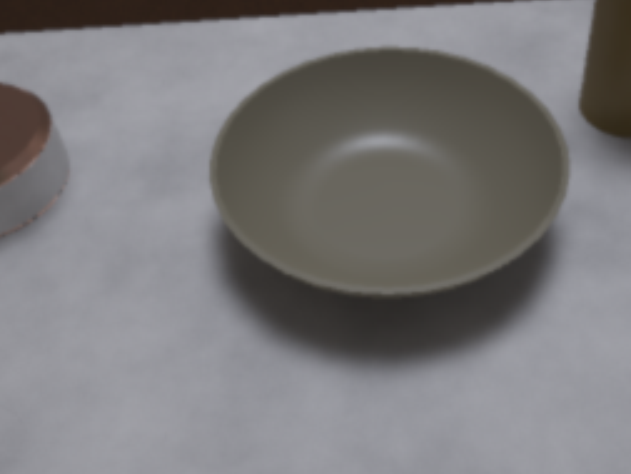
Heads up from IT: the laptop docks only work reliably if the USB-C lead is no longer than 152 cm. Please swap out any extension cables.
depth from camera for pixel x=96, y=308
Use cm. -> 32.5 cm
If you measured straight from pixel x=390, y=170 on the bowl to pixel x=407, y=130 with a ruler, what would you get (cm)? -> 2.6 cm
